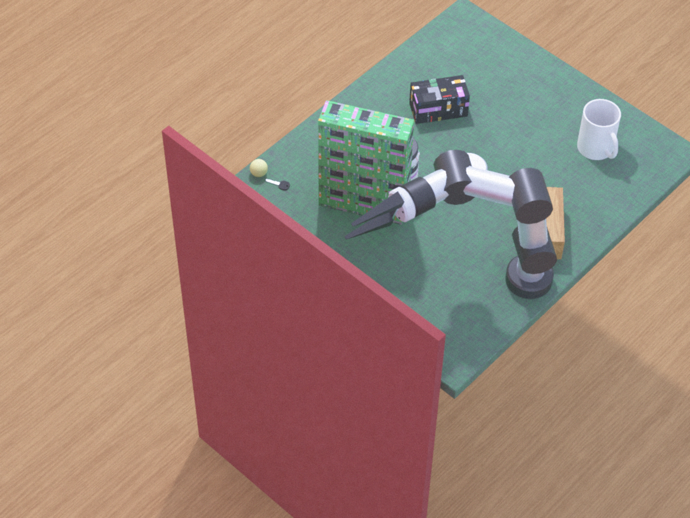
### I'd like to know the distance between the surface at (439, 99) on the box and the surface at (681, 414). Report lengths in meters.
1.24 metres

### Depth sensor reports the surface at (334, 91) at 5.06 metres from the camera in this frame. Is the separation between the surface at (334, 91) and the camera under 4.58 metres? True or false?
false

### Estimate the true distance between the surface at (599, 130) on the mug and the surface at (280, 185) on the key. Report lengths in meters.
0.71 metres

